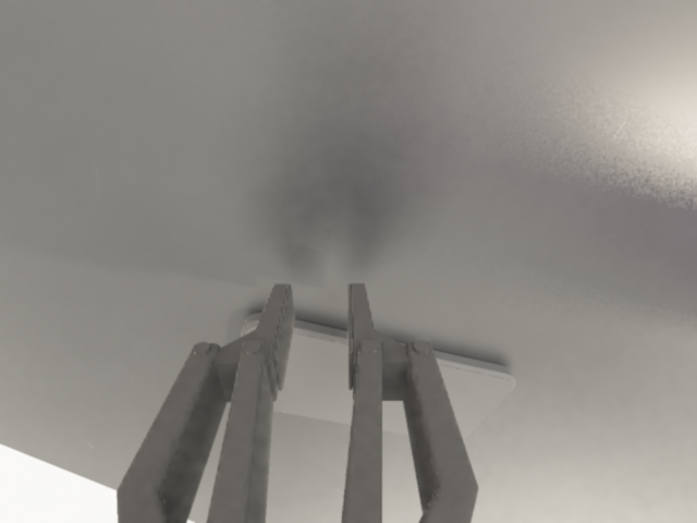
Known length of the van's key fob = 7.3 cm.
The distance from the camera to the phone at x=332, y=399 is 18.5 cm.
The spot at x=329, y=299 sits 15.6 cm from the camera.
